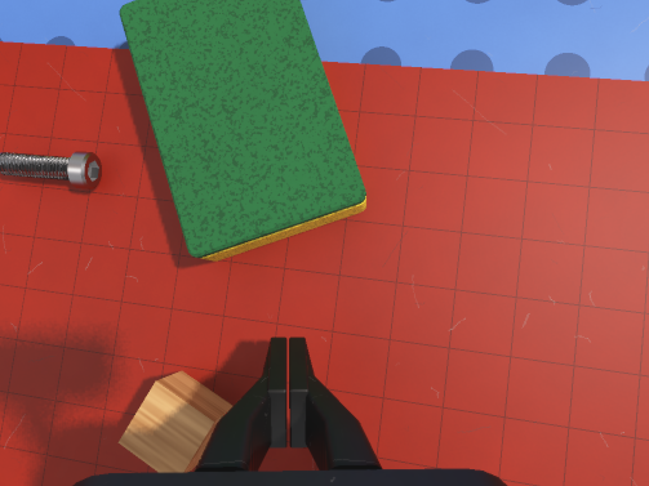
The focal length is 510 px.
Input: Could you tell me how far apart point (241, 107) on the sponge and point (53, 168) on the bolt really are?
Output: 87 millimetres
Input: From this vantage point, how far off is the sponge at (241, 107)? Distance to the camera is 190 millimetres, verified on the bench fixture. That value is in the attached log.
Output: 190 millimetres
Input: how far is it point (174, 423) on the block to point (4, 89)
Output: 172 millimetres
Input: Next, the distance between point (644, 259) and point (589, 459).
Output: 77 millimetres
